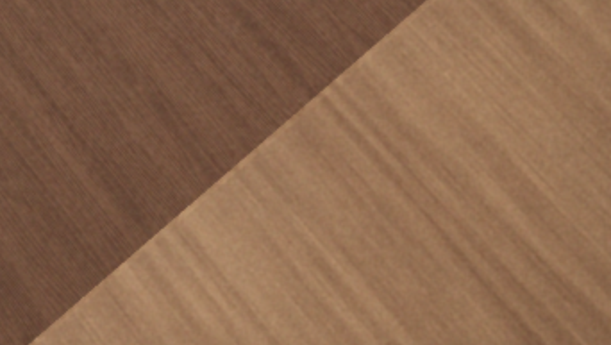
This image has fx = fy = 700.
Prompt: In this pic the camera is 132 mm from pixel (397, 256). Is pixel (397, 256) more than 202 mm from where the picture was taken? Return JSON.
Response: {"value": false}

